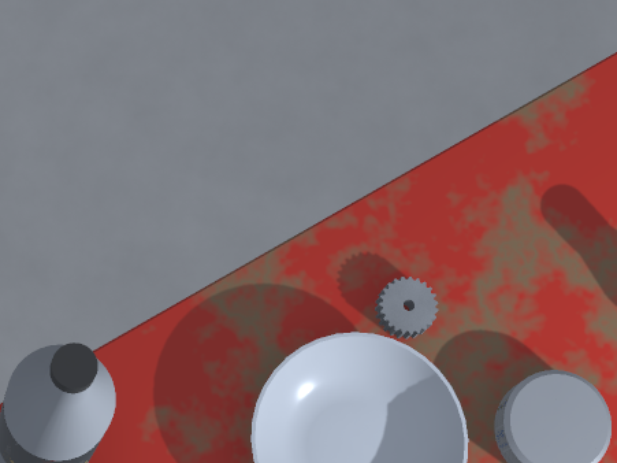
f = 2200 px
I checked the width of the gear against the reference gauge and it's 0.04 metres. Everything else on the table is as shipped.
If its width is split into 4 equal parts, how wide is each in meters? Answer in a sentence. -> Going by the figure you gave, it's 0.01 metres.
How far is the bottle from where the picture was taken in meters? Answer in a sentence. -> Seen from the camera, the bottle lies at a depth of 1.29 metres.
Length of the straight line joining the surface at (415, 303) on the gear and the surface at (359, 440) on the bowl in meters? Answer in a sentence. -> As the crow flies, the surface at (415, 303) on the gear to the surface at (359, 440) on the bowl is 0.1 metres.
